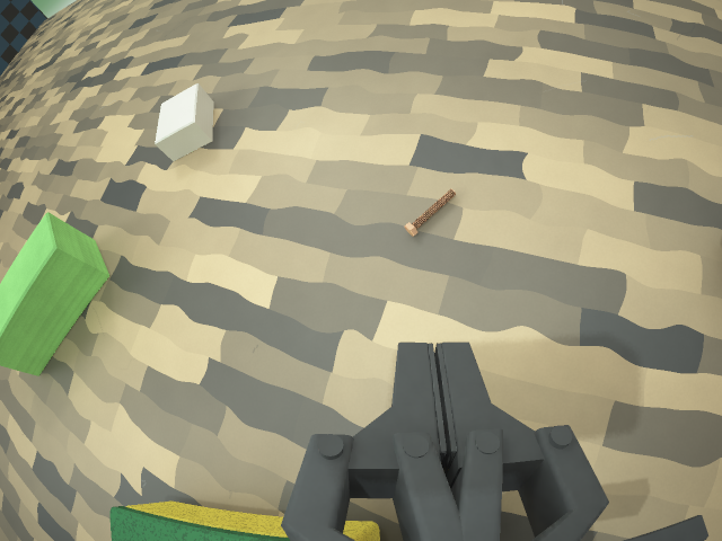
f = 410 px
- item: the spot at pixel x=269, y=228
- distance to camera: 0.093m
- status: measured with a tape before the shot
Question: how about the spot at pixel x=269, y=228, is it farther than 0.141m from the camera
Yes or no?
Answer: no

